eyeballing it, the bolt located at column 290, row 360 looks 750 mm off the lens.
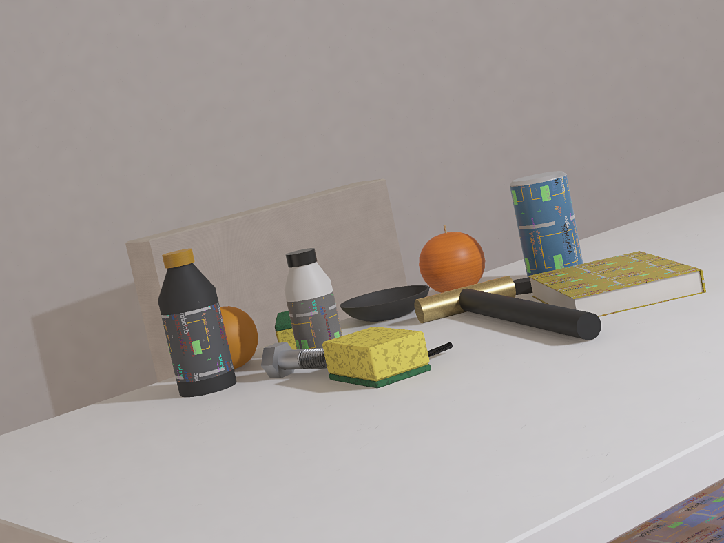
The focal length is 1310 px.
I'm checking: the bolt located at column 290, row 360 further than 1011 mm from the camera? Yes.
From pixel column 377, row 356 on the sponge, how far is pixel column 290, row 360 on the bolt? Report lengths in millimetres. 149 mm.
